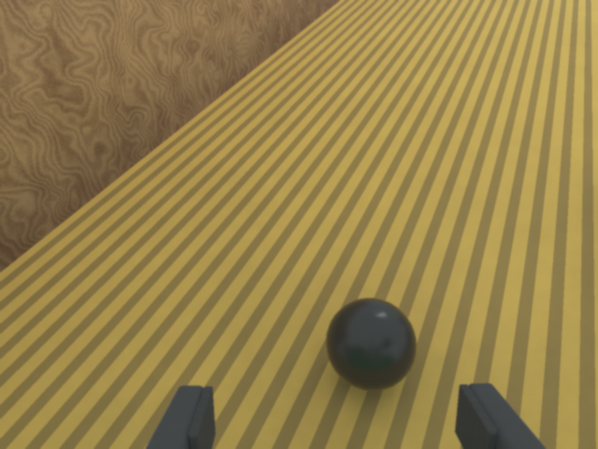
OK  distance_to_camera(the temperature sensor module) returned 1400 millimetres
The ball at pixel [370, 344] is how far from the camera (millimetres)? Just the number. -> 193
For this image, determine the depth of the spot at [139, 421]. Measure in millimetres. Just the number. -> 216
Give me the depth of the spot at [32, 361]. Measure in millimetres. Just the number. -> 246
